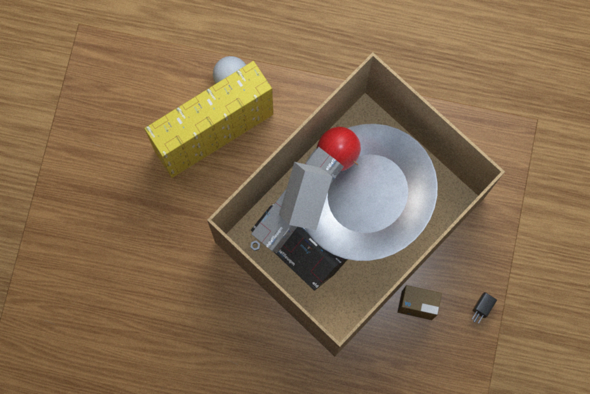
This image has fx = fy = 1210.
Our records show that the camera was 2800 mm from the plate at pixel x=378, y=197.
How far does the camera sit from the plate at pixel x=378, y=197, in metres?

2.8 m

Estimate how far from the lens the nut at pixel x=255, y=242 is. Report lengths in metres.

2.91 m

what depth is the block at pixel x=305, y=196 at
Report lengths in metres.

2.63 m

